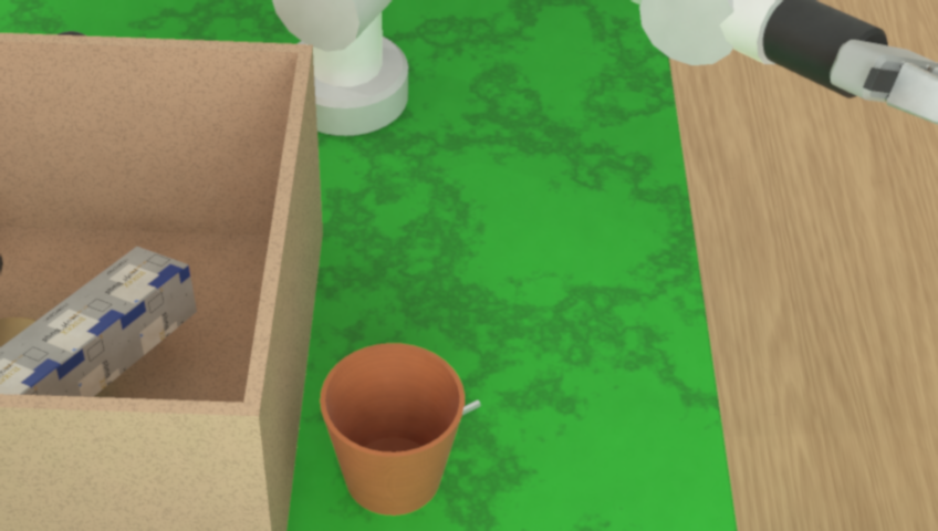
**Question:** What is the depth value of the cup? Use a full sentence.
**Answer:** The cup has a depth from the camera of 93.7 centimetres.

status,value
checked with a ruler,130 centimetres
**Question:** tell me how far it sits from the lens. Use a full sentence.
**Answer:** Seen from the camera, the cup lies at a depth of 130 centimetres.

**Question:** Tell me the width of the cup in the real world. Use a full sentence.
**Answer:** The width of the cup is 11.1 centimetres.

